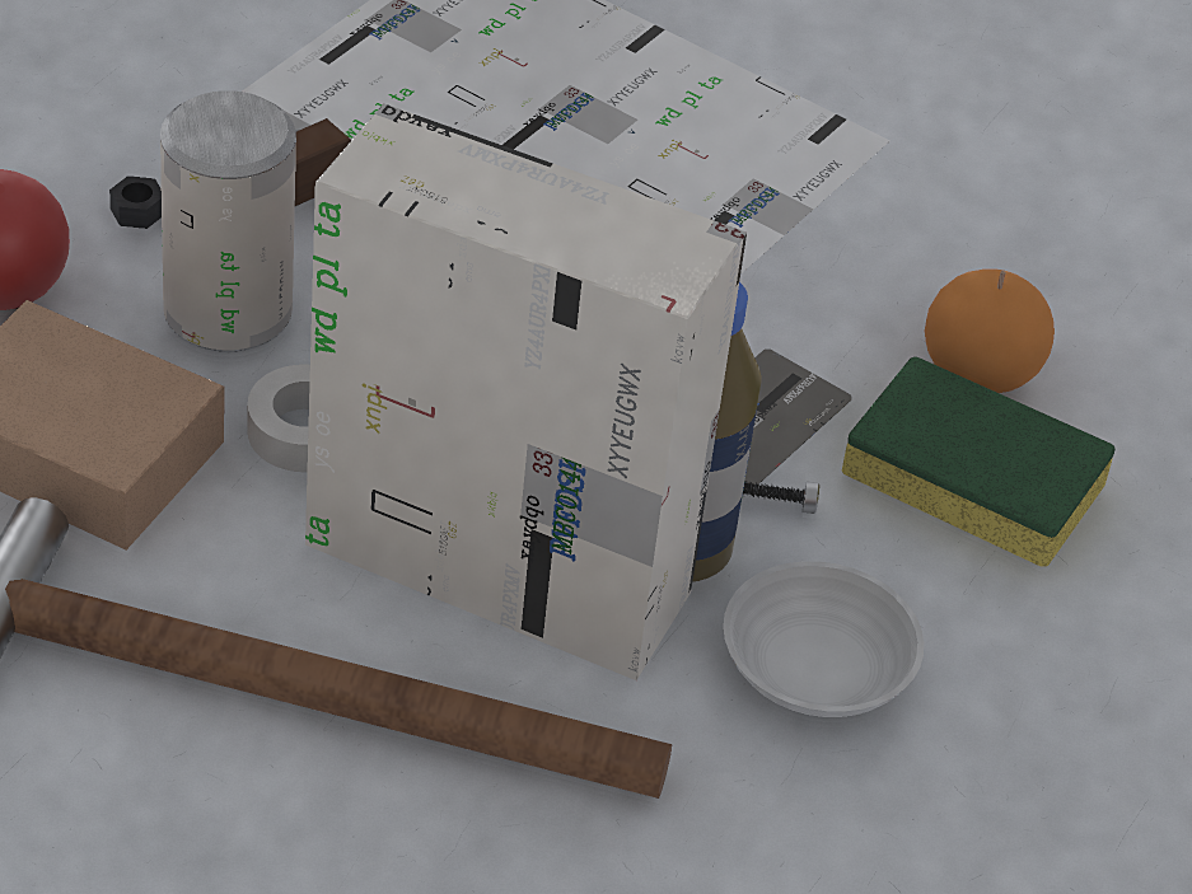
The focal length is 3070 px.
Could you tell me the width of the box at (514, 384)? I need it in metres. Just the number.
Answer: 0.19
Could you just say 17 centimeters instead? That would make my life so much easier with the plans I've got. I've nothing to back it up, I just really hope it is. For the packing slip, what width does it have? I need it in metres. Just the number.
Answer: 0.19
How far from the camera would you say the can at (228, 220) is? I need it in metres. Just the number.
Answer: 1.49
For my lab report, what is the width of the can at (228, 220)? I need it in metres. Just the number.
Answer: 0.06
